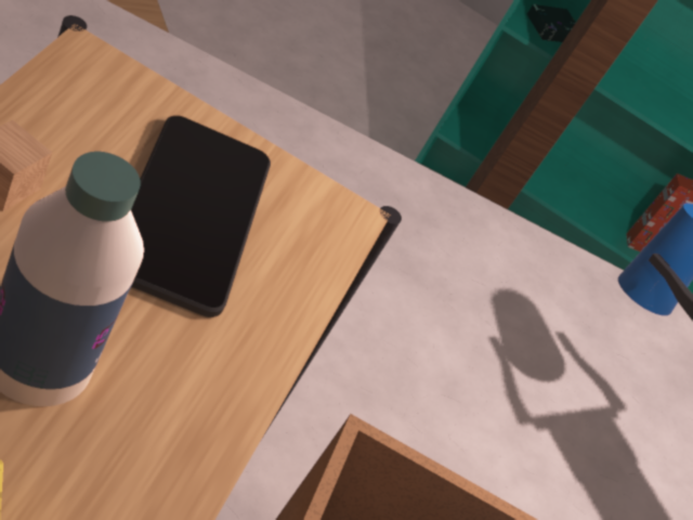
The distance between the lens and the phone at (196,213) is 713 mm.
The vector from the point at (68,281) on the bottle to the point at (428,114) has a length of 2405 mm.
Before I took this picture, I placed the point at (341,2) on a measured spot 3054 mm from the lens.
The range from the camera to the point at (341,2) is 3054 mm.
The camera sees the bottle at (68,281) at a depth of 526 mm.
